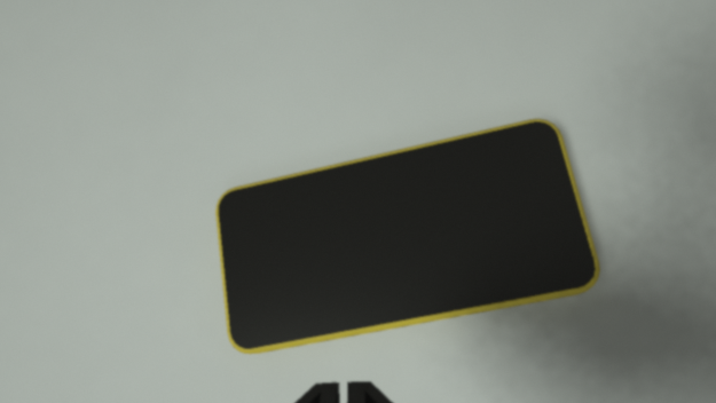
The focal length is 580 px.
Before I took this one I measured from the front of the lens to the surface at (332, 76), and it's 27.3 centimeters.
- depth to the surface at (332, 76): 27.3 centimeters
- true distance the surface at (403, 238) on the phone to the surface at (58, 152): 18.2 centimeters
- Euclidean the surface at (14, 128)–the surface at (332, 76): 17 centimeters
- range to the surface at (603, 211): 23.4 centimeters
